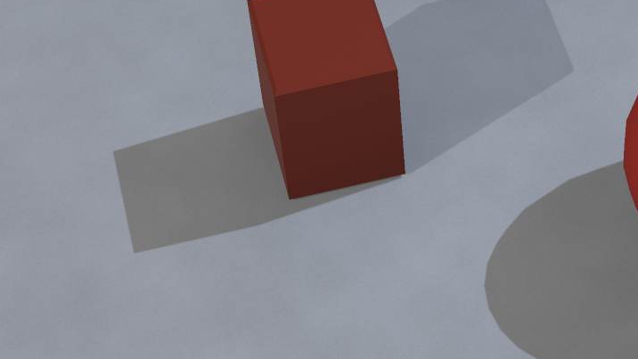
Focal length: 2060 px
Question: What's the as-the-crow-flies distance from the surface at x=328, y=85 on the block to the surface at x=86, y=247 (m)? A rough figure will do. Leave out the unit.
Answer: 0.1

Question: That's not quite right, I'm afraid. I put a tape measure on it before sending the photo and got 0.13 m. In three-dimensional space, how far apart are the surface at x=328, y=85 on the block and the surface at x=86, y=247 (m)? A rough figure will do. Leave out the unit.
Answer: 0.13

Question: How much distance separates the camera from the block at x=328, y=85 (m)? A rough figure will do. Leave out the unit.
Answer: 0.83

